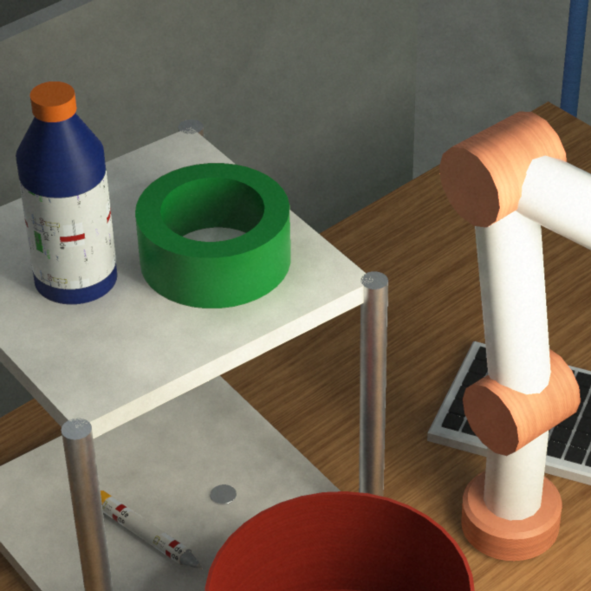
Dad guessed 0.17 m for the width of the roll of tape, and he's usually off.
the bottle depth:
1.27 m
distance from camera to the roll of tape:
1.31 m
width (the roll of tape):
0.11 m
